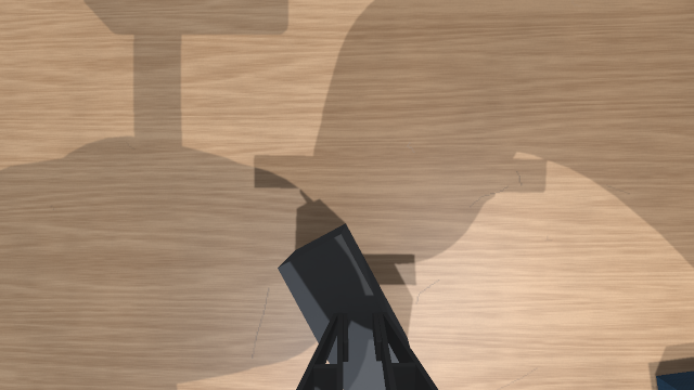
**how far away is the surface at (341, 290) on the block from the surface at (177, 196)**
They're about 9.6 centimetres apart.

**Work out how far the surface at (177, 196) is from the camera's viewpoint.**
Roughly 19 centimetres.

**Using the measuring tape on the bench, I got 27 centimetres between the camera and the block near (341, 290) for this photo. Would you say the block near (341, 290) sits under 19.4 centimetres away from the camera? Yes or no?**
No

